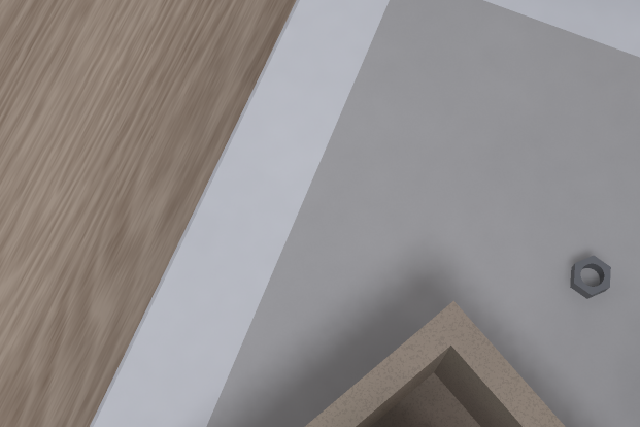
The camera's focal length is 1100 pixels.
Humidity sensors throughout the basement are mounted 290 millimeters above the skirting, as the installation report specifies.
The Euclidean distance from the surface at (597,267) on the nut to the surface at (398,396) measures 118 millimeters.
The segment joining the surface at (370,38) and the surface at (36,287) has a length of 840 millimeters.
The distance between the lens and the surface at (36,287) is 1276 millimeters.
